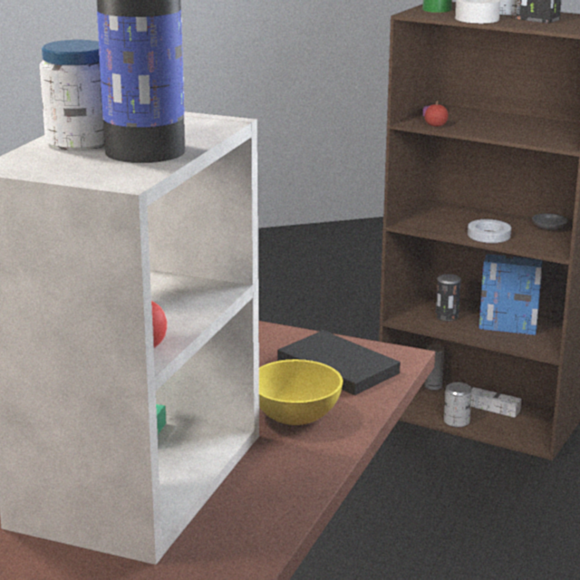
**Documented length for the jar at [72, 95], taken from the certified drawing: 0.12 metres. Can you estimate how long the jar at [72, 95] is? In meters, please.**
0.12

